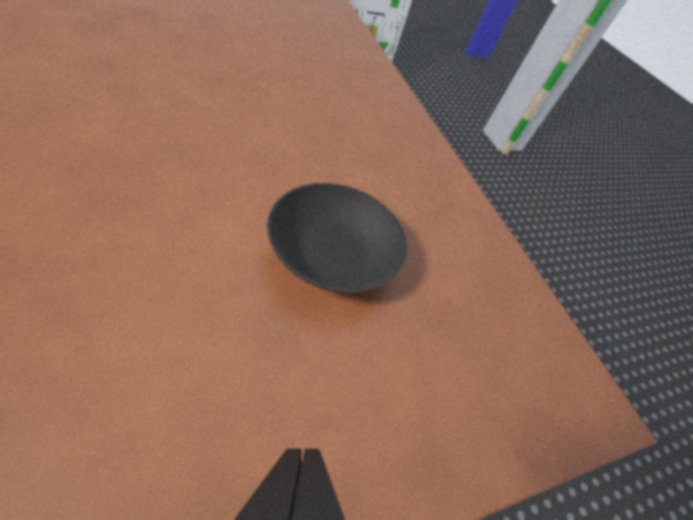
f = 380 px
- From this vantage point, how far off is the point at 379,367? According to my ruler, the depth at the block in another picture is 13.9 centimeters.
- approx. 33.5 centimeters
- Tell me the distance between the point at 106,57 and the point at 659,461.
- approx. 180.8 centimeters
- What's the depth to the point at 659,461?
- approx. 125.6 centimeters
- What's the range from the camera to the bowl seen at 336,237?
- approx. 41.2 centimeters
